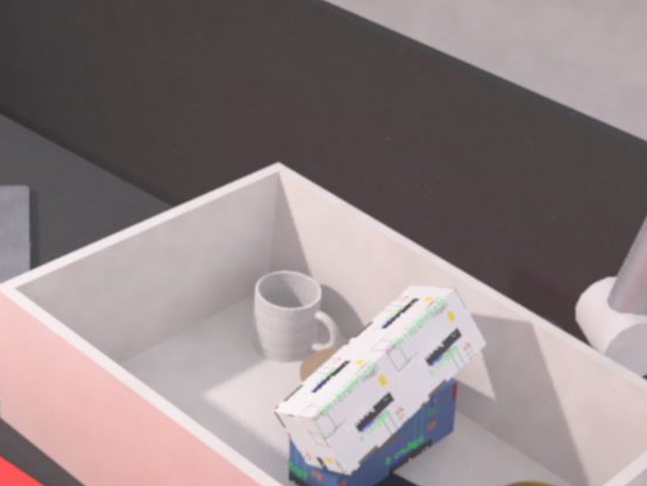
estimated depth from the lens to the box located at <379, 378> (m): 1.47
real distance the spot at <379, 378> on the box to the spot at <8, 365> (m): 0.39
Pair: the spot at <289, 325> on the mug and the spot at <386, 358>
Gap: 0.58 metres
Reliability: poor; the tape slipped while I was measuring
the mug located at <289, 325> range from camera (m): 1.71
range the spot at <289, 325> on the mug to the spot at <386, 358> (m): 0.26
